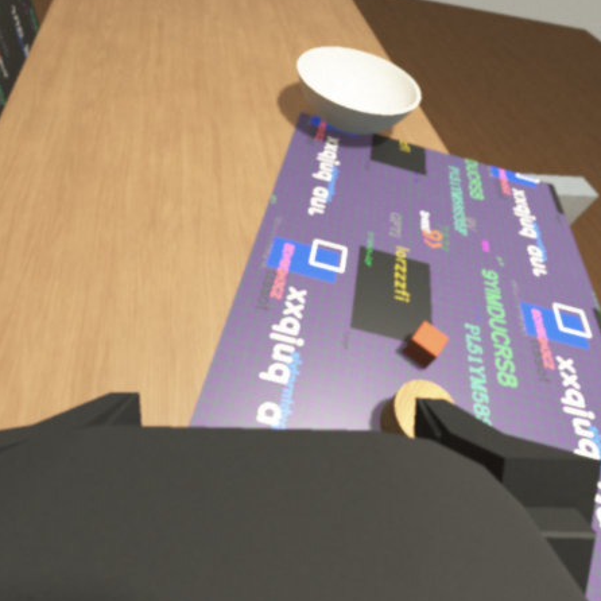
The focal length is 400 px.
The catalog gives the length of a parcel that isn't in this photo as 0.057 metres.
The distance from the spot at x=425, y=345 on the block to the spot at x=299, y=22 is 0.691 metres.
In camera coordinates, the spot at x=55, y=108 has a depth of 0.447 metres.
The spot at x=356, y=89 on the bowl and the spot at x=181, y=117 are 0.262 metres apart.
